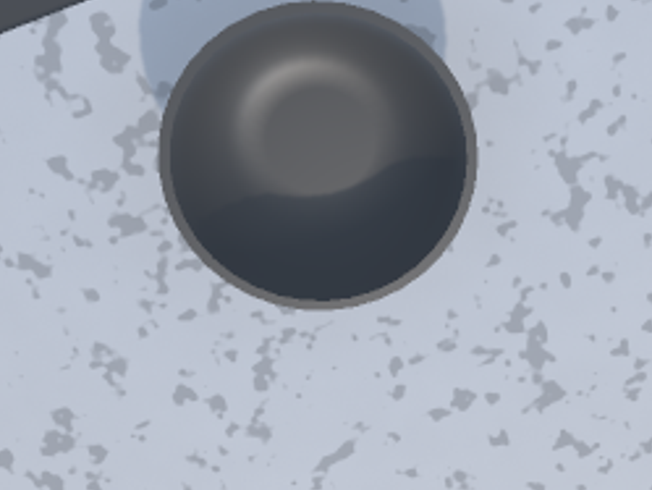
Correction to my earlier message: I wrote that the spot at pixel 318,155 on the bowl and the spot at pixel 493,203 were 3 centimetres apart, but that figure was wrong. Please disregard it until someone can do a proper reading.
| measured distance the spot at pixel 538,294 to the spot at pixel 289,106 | 10 centimetres |
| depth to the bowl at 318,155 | 28 centimetres |
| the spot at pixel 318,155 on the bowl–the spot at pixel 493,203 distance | 6 centimetres |
